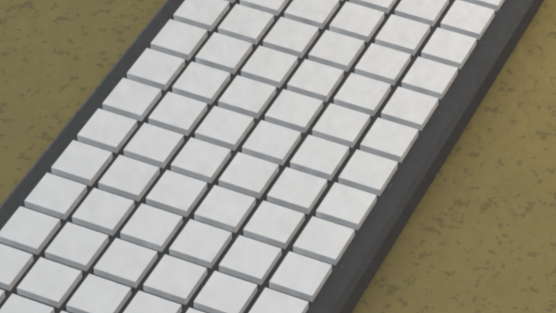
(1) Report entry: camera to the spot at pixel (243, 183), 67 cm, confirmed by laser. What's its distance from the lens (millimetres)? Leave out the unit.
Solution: 670
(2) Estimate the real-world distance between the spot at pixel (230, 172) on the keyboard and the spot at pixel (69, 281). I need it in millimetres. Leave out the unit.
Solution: 62
